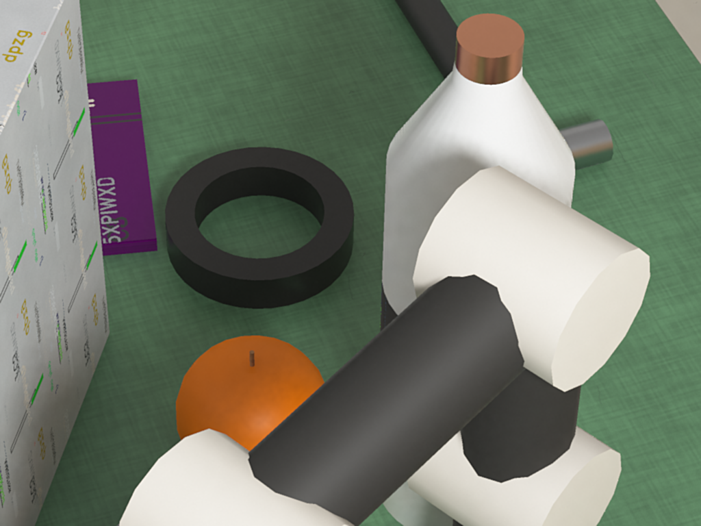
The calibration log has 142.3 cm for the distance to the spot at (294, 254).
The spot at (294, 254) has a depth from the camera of 142.3 cm.
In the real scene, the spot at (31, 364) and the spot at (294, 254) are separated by 23.4 cm, point to point.
